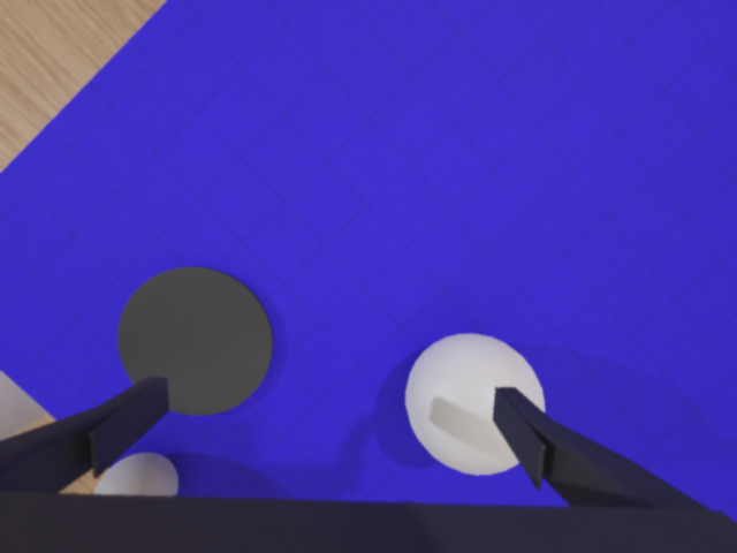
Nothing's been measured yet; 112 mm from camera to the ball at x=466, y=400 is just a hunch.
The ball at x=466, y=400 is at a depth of 150 mm.
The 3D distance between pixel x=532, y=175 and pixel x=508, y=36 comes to 76 mm.
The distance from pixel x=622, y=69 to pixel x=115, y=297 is 313 mm.
